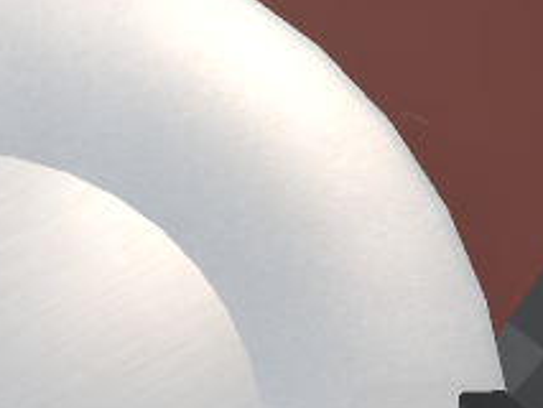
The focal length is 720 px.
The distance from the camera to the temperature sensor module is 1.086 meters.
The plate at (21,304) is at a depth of 0.175 meters.
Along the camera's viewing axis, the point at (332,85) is 0.162 meters out.
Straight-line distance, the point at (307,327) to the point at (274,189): 0.035 meters.
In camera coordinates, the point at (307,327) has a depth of 0.175 meters.
